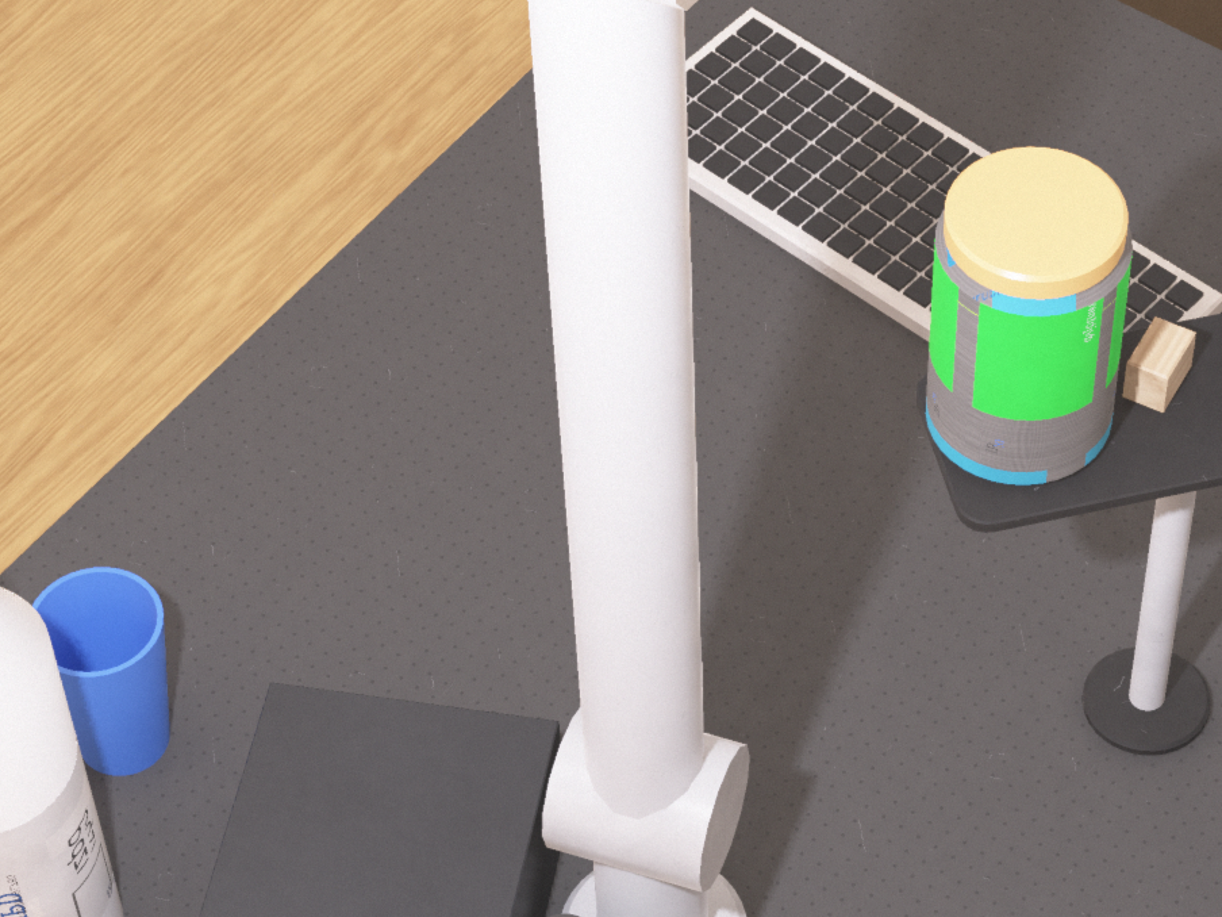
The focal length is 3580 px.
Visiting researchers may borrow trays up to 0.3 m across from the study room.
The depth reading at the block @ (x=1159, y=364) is 1.66 m.
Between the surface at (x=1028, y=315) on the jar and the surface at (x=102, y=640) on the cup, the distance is 0.56 m.
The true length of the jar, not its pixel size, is 0.16 m.
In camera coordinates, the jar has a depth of 1.55 m.
